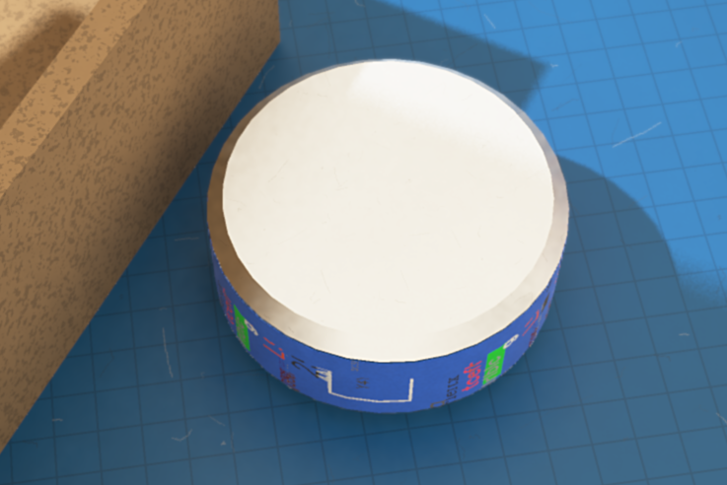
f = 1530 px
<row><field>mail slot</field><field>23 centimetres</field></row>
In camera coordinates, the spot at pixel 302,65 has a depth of 42.2 centimetres.
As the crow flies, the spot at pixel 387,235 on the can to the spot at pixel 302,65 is 8.7 centimetres.
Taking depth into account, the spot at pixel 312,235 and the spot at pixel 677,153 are 11.2 centimetres apart.
